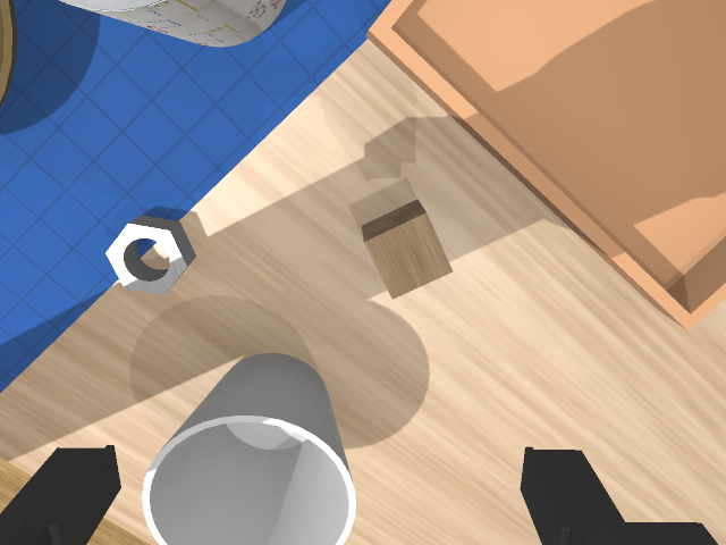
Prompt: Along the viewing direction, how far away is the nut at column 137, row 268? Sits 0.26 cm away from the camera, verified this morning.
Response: I think there's been a mix-up: it looks like 0.256 m, not 0.26 cm.

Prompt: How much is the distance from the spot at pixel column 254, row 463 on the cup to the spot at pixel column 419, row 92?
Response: roughly 0.208 m

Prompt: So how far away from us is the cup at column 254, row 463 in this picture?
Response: roughly 0.288 m

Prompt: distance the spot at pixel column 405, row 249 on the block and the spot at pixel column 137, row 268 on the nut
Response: roughly 0.129 m

